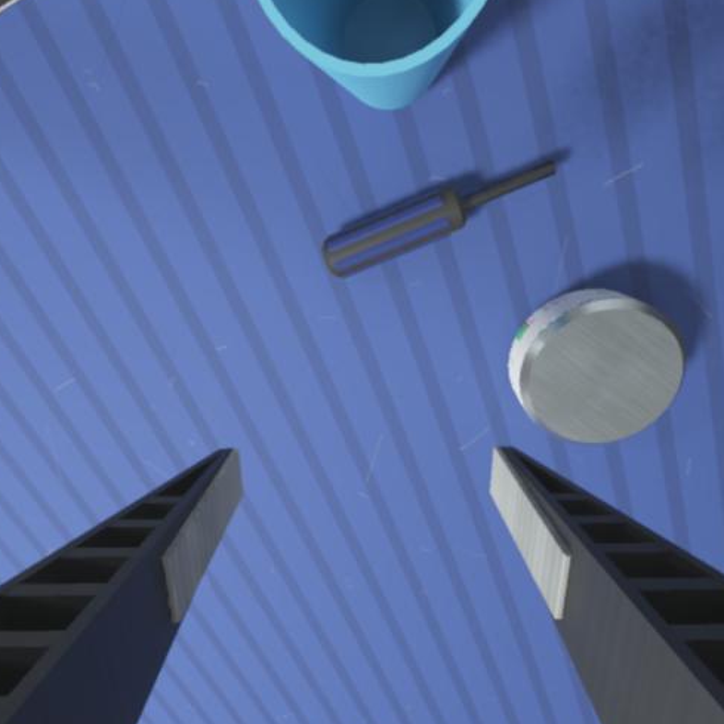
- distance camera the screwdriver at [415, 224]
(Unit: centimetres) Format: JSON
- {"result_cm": 21.8}
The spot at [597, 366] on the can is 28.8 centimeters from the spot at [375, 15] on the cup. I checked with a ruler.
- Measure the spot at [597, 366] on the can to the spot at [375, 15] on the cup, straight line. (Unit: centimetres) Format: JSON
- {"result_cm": 28.8}
